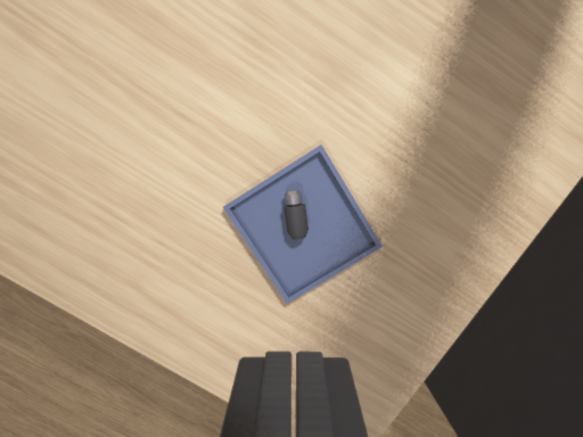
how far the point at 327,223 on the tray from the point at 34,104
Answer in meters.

0.296 m

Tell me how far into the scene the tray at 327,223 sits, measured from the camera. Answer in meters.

0.333 m

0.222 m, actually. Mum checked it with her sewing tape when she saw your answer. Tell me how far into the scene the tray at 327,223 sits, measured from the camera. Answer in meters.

0.222 m

